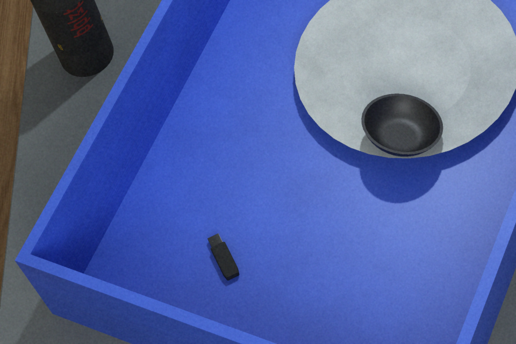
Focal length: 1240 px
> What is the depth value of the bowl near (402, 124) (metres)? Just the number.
1.24
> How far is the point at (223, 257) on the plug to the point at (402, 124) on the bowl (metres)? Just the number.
0.22
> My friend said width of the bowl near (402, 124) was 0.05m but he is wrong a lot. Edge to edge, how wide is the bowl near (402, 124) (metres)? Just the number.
0.08
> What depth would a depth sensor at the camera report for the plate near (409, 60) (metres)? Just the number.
1.29
